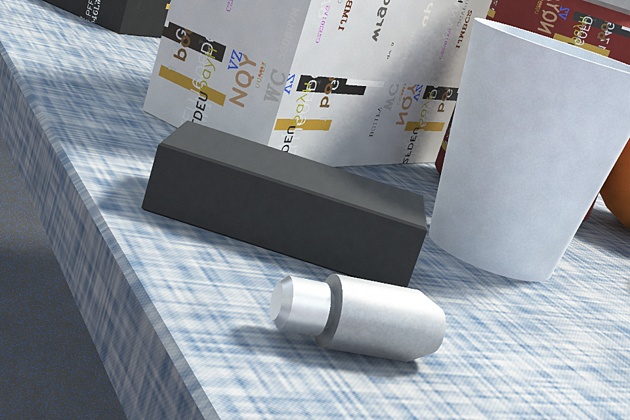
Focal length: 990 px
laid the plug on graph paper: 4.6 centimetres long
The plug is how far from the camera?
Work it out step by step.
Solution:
Actual span ≈ 4.6 cm, as given
Edges: (270, 300), (445, 330)
Span in pixels = √((445 - 270)² + (330 - 300)²) = 178 px
Depth = focal length × actual span / span in pixels = 990 × 4.6 / 178 = 25.6 cm
